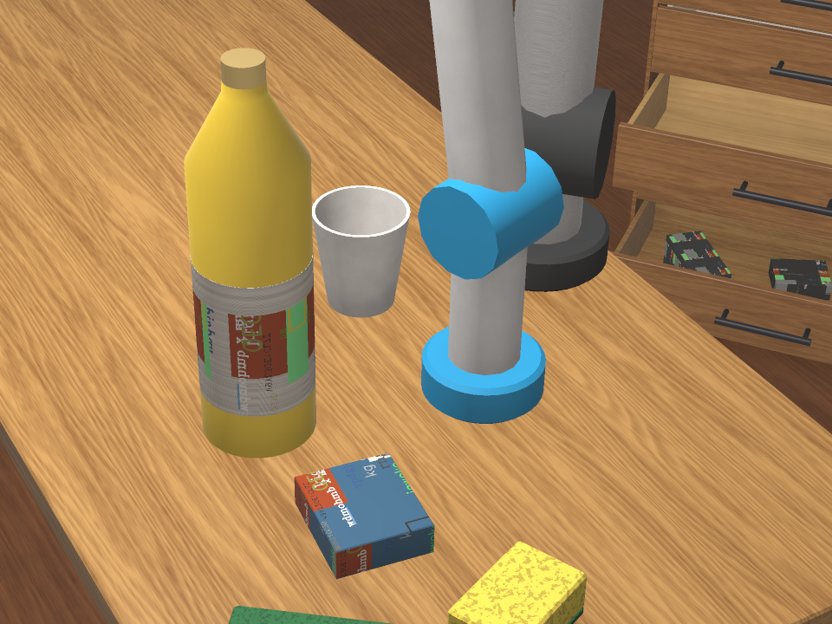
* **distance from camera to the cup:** 136.5 cm
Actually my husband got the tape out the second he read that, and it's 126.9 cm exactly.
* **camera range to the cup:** 126.9 cm
